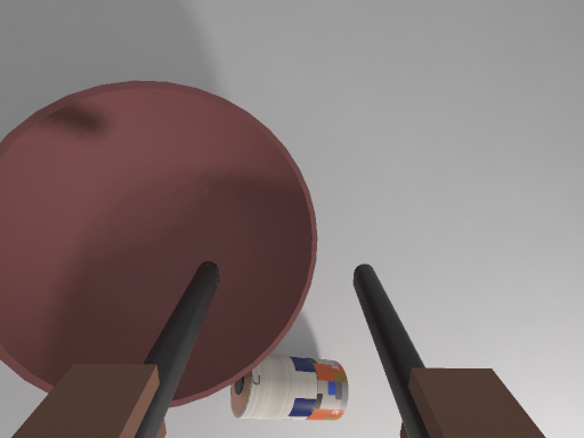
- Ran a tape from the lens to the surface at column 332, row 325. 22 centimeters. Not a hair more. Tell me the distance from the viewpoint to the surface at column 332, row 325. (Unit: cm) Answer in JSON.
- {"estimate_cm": 22}
